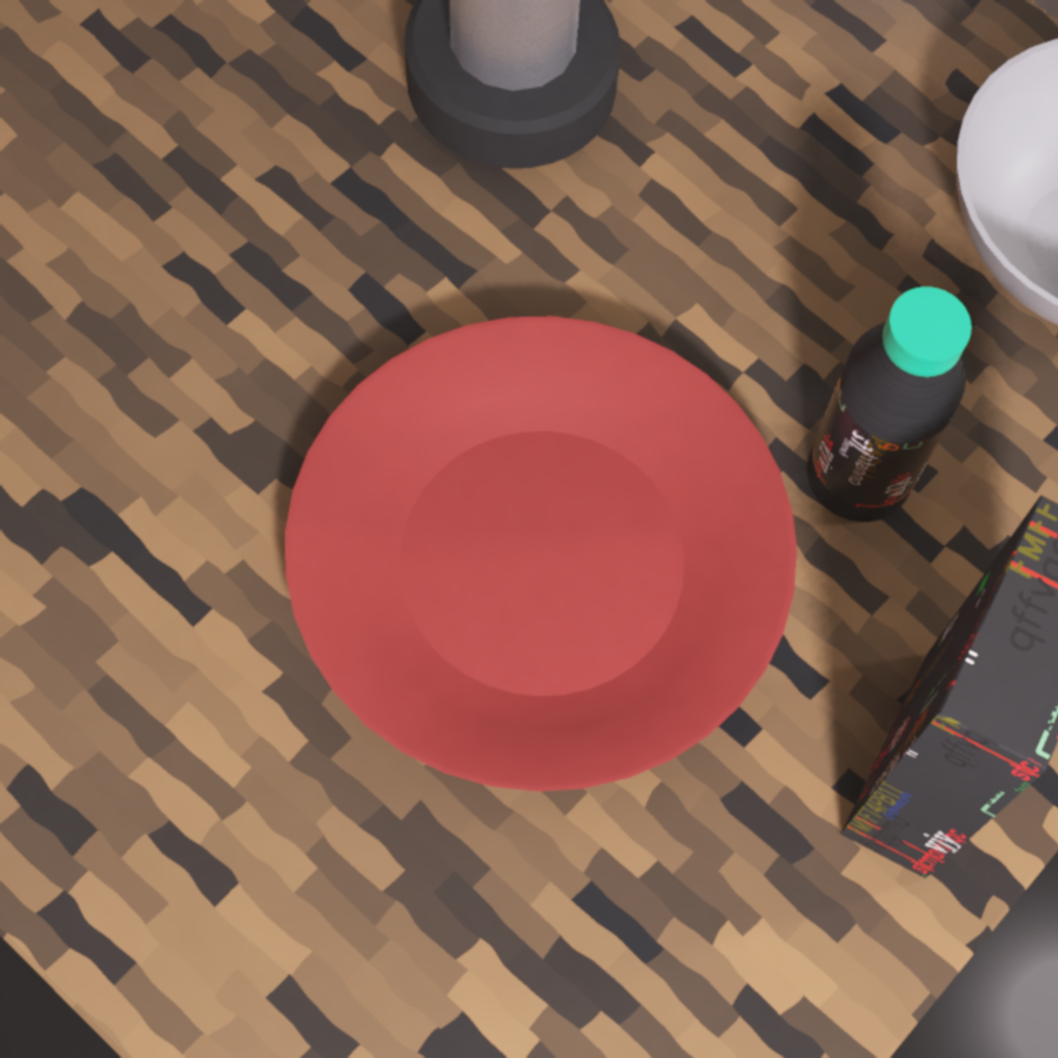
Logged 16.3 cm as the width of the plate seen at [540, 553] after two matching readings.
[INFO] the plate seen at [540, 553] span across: 16.3 cm
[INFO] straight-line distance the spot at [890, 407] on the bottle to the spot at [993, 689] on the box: 11.9 cm
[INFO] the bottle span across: 3.6 cm
